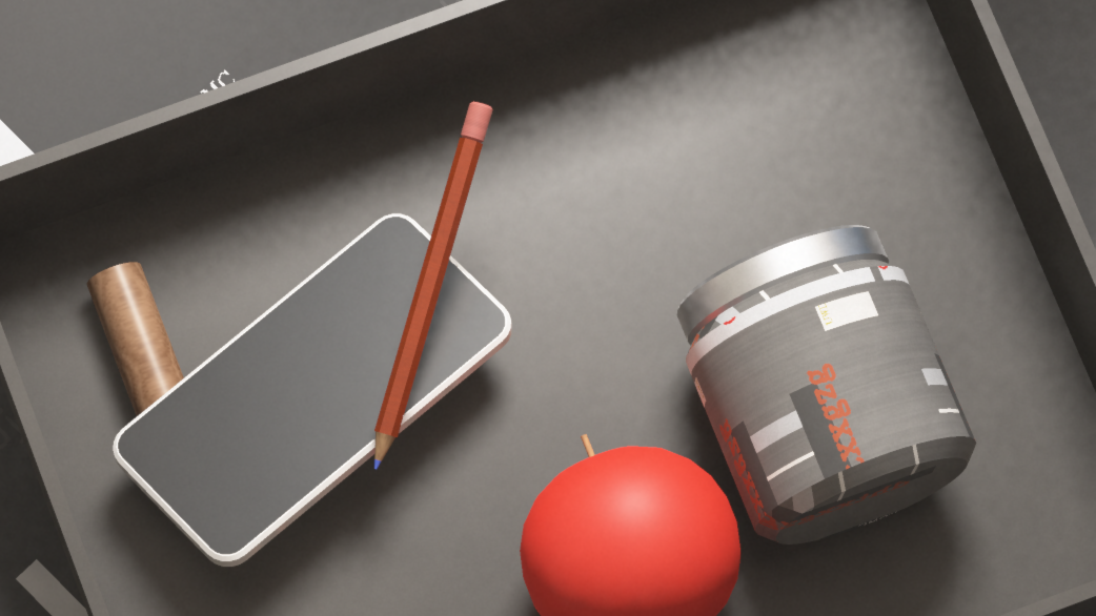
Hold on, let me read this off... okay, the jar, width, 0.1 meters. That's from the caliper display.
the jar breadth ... 0.1 meters
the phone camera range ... 2.3 meters
